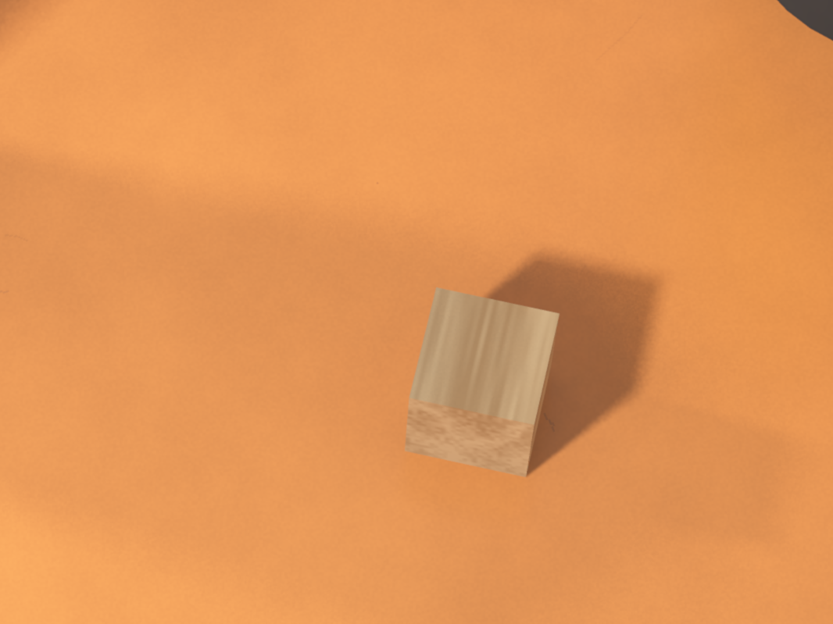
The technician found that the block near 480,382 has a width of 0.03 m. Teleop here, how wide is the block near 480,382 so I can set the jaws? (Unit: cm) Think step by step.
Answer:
Actual size = 3.0 cm (given)
No estimate is needed, so the answer is 3.0 cm.
